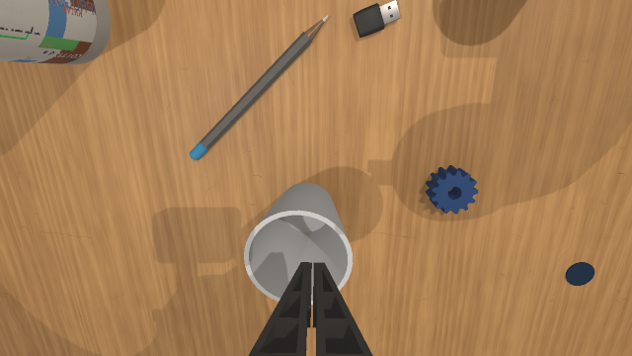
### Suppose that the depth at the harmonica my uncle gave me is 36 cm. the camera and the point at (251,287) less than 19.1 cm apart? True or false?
False

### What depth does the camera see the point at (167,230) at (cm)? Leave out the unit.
27.7

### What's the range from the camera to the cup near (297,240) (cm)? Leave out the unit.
25.5

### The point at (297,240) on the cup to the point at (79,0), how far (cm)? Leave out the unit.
21.9

